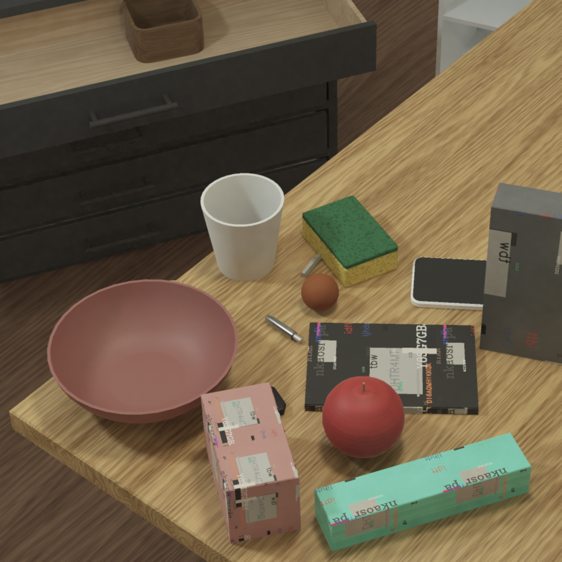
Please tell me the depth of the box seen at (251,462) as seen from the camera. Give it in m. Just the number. 1.36
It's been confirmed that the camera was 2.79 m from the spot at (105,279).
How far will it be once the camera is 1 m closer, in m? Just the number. 1.79
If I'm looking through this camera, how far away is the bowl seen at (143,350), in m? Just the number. 1.57
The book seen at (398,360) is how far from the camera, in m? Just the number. 1.54
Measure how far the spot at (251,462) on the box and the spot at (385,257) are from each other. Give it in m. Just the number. 0.36
